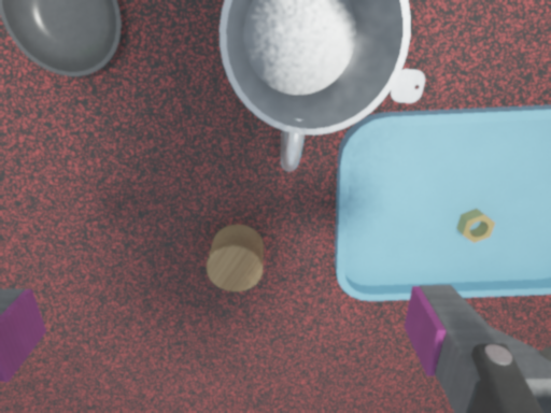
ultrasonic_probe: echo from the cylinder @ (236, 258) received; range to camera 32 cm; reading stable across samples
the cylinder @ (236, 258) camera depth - 32 cm
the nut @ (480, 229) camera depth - 34.3 cm
